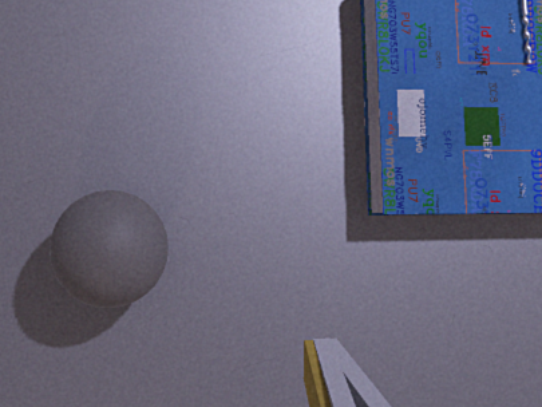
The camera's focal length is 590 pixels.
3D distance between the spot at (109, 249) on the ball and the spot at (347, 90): 0.17 m
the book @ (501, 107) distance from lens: 0.33 m
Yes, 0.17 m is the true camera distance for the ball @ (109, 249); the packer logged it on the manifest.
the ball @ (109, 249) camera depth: 0.17 m
